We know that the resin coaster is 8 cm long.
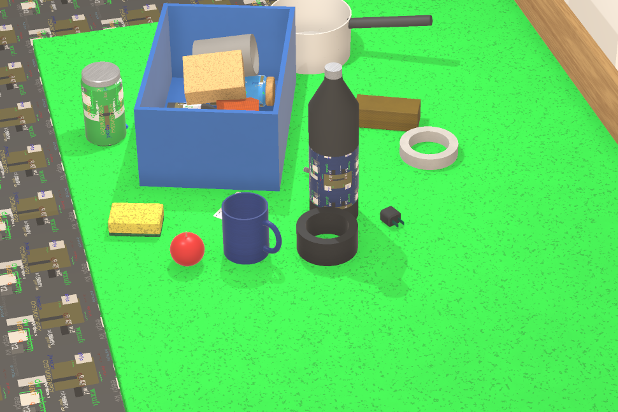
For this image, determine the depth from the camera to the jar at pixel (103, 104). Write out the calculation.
Physical size ≈ 16.3 cm
Opposite edges: (99, 61), (107, 146)
Size in pixels = √((107 - 99)² + (146 - 61)²) = 85 px
Focal length ≈ 1790 px
Depth = focal length × physical size / size in pixels = 1790 × 16.3 / 85 = 343.3 cm
